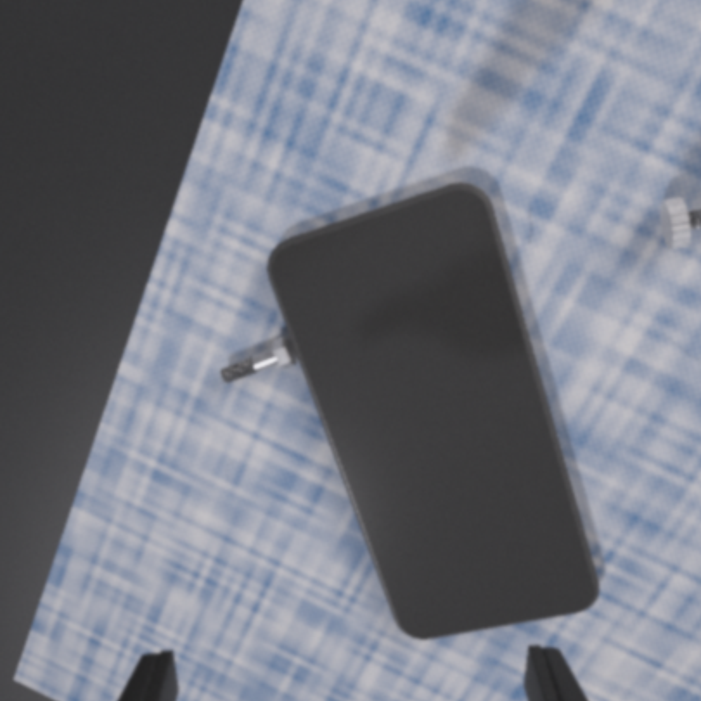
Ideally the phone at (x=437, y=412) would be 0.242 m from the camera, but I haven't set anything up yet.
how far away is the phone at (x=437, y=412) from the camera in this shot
Maybe 0.238 m.

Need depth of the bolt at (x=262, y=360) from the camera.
Depth: 0.244 m.

